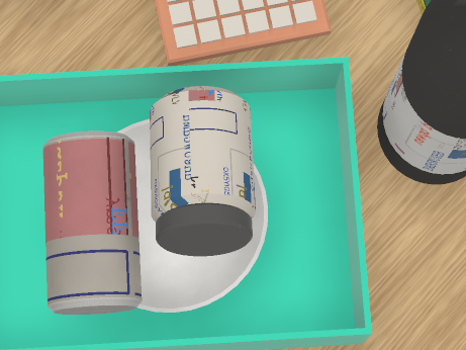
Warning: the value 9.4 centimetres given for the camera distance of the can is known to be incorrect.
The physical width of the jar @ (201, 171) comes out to 7.2 centimetres.
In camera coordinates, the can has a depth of 101.9 centimetres.
